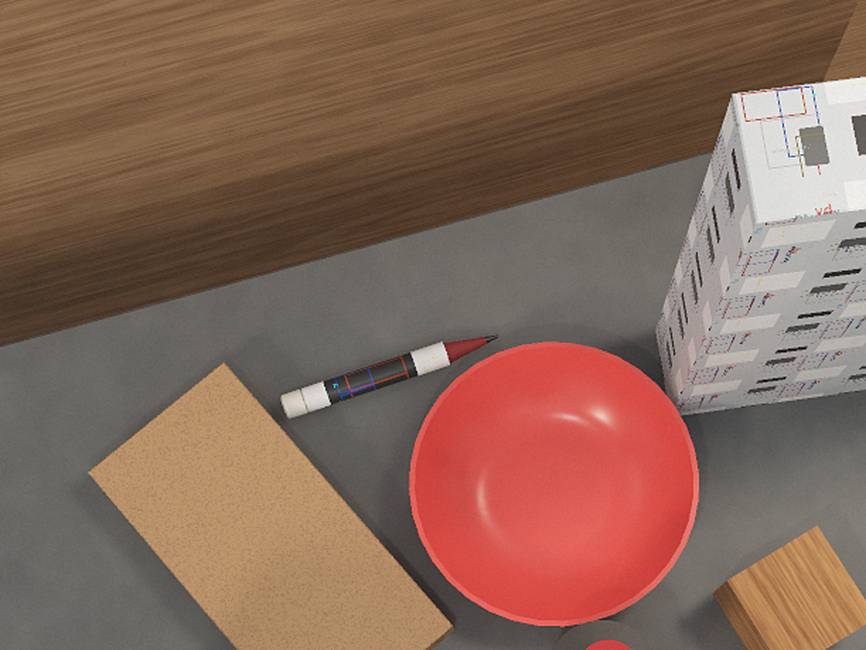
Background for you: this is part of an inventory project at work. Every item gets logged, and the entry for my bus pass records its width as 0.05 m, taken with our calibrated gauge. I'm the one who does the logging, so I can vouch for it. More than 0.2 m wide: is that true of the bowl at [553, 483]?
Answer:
No.
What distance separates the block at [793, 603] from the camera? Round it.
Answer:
Approx. 0.76 m.
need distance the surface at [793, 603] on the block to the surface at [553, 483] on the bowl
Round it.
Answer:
Approx. 0.15 m.
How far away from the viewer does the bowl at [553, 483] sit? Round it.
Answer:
Approx. 0.83 m.
